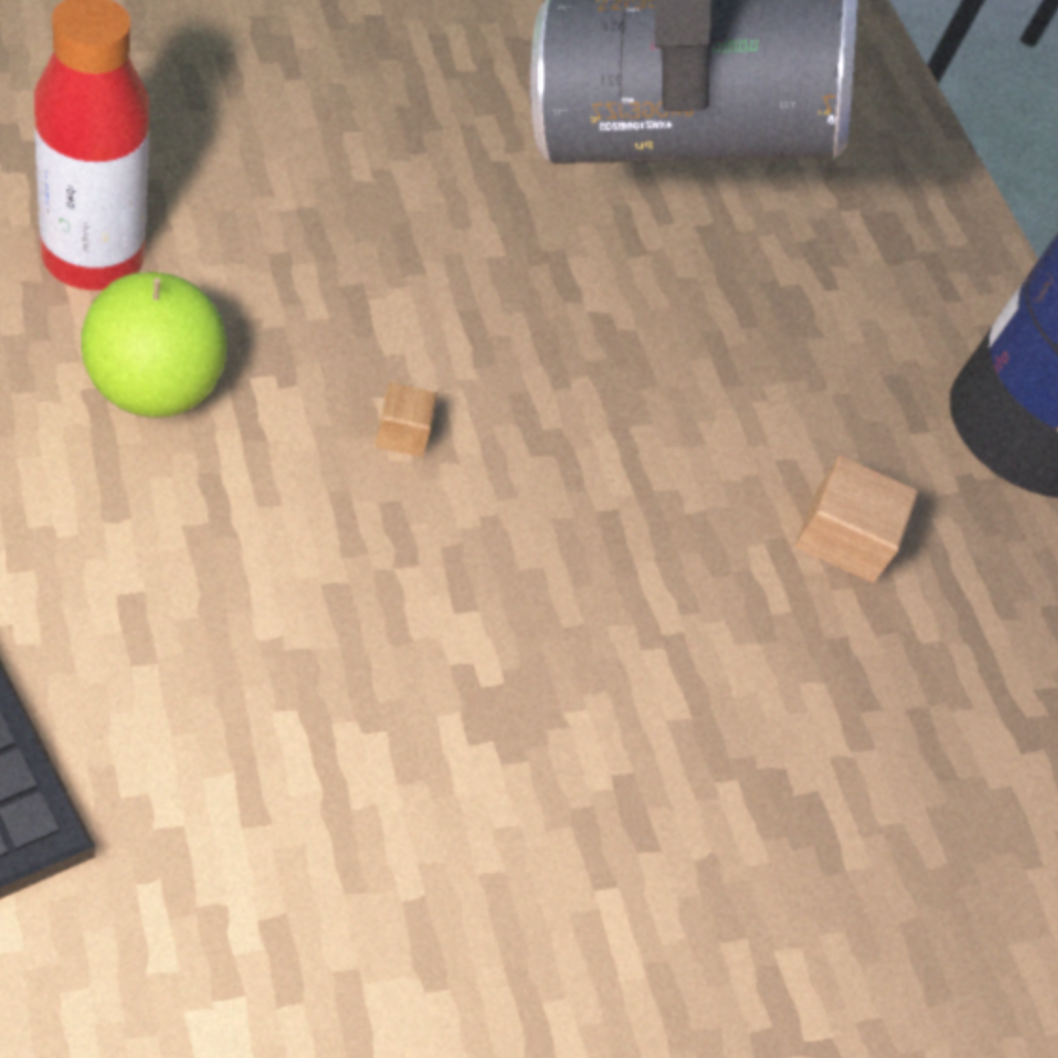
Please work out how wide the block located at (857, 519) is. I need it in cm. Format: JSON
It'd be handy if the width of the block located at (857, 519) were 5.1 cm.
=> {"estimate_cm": 4}
